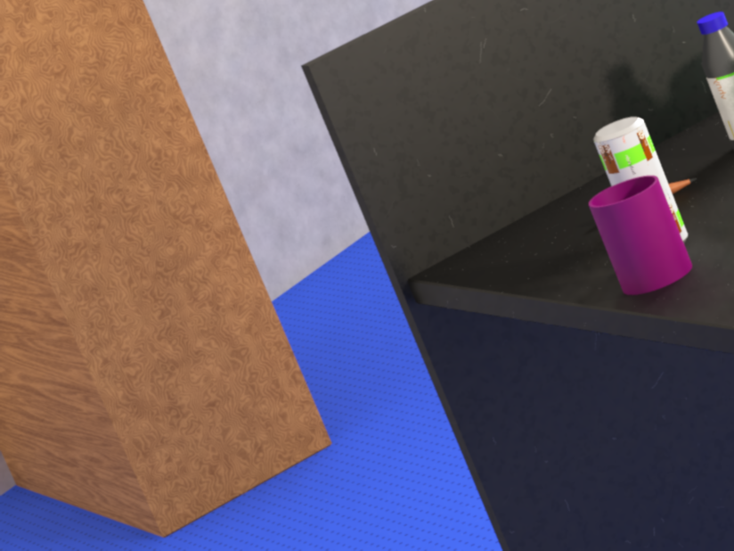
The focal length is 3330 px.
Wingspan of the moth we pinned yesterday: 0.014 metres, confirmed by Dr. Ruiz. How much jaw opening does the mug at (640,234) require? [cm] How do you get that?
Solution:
Distance from the camera ≈ 321.3 cm
Edge pixels: (606, 248), (674, 221)
Span in pixels = √((674 - 606)² + (248 - 221)²) = 73 px
Real span = distance from the camera · span in pixels / focal length = 321.3 · 73 / 3330 = 7.0 cm
